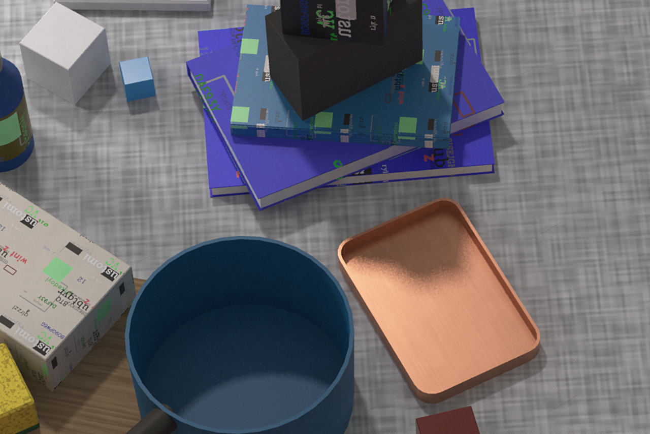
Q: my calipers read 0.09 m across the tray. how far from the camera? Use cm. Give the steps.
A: Actual size ≈ 9.0 cm (as stated)
Edges: (379, 335), (497, 264)
Size in the image = √((497 - 379)² + (335 - 264)²) = 138 px
Focal length ≈ 3050 px
Distance = focal length · actual size / size in the image = 3050 · 9.0 / 138 = 198.9 cm
